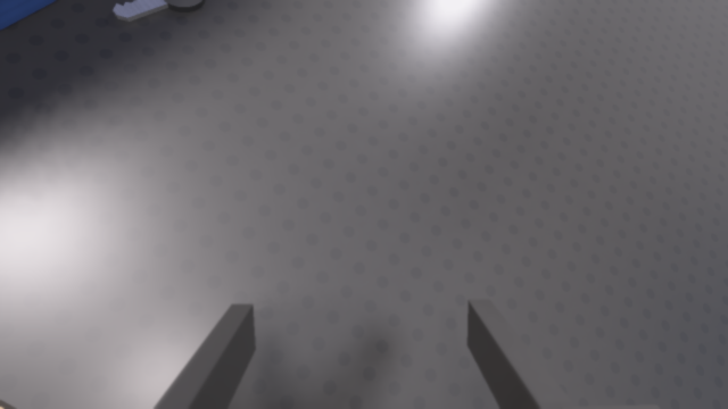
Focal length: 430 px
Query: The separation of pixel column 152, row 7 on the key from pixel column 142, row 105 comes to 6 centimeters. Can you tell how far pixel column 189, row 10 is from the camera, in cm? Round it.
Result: 24 centimeters
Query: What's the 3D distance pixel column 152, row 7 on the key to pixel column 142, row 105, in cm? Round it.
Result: 6 centimeters
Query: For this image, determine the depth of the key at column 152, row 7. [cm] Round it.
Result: 24 centimeters
